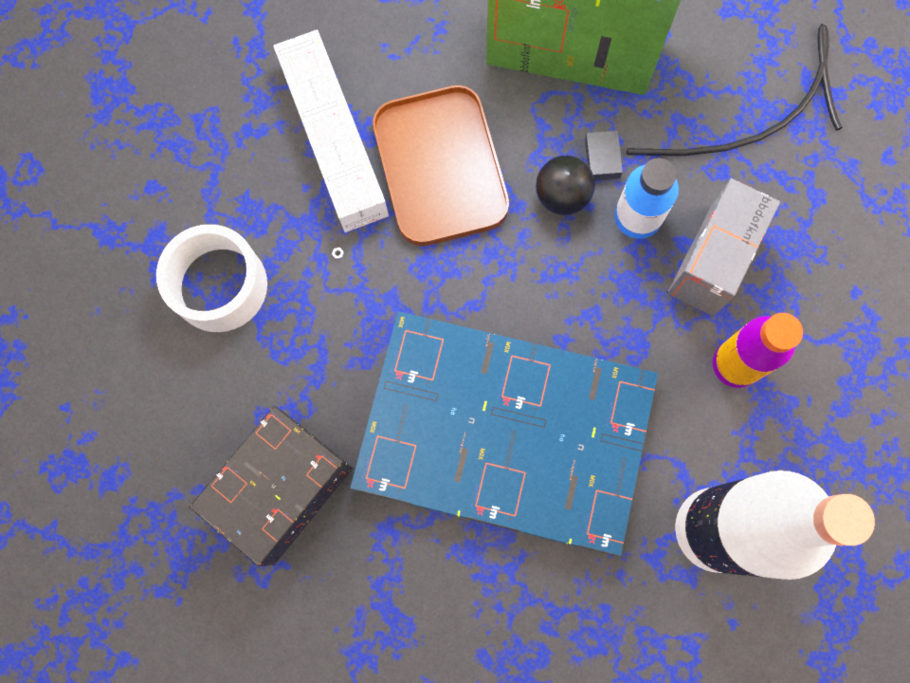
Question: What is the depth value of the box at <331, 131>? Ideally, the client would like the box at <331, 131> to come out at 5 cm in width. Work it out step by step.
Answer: Real size: about 4.6 cm
Endpoints: (309, 139), (353, 122)
Size in pixels = sqrt((353 - 309)^2 + (139 - 122)^2) = 47 px
Focal length: about 920 px
Depth = focal length * real size / size in pixels = 920 * 4.6 / 47 = 90.0 cm
